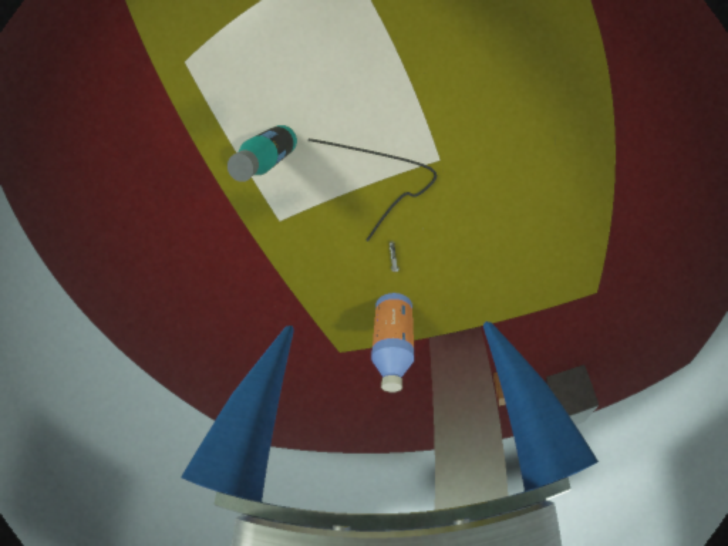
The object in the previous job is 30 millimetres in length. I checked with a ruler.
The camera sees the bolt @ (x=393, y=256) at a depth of 424 millimetres.
